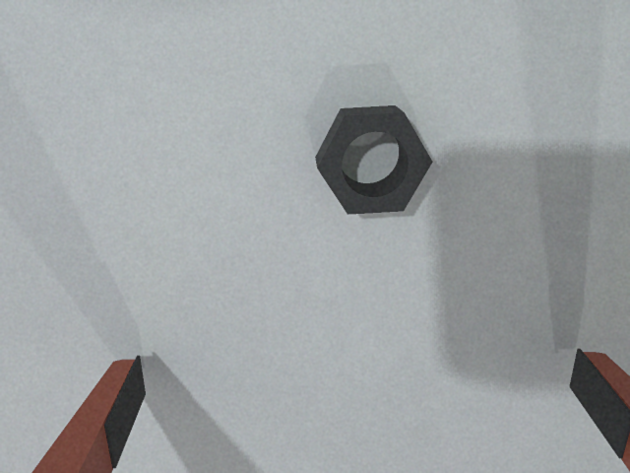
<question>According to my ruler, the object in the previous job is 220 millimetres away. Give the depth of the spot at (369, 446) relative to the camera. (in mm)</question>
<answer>119 millimetres</answer>
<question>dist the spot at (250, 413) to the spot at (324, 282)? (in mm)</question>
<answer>33 millimetres</answer>
